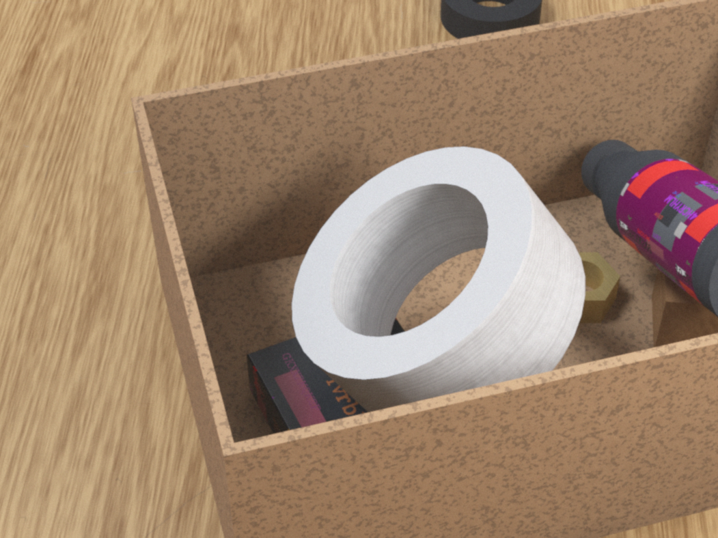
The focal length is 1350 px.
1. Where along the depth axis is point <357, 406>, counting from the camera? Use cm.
59.3 centimetres
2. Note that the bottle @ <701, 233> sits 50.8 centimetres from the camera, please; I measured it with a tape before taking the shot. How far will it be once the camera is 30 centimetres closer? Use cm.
20.8 centimetres
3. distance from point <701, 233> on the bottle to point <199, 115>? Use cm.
20.5 centimetres
